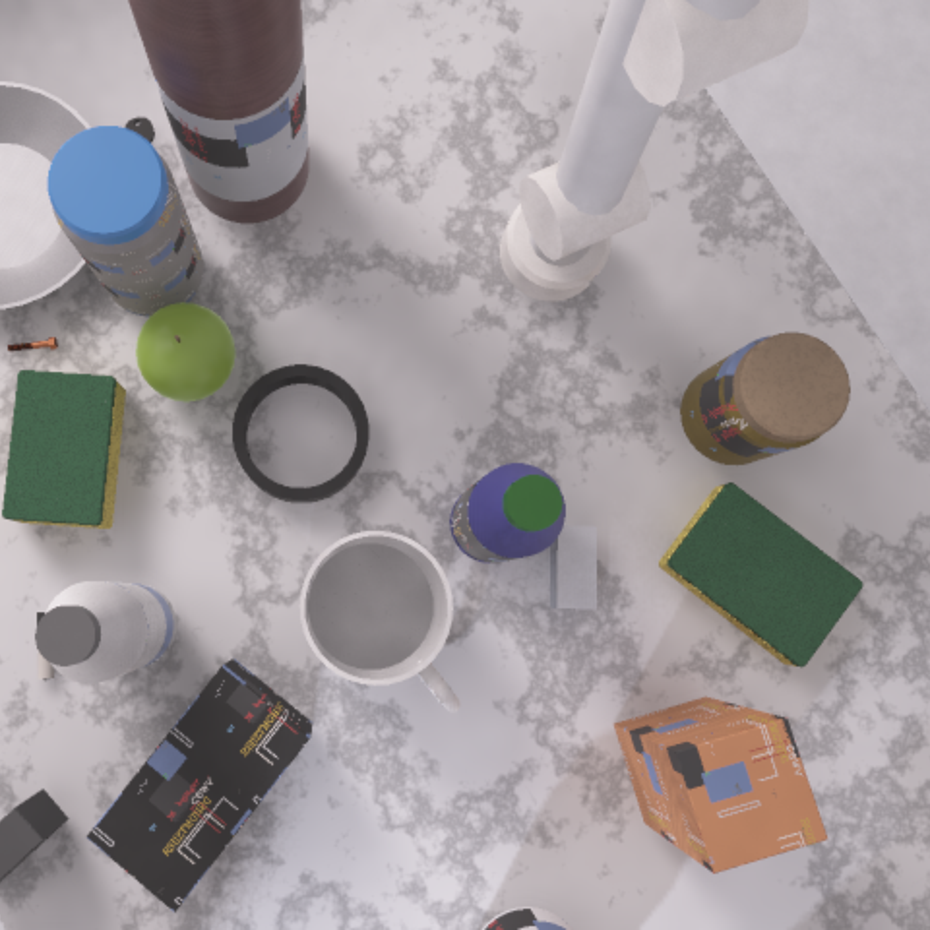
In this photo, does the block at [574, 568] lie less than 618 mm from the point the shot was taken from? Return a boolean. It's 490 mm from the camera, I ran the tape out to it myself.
true
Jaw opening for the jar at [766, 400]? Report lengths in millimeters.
50
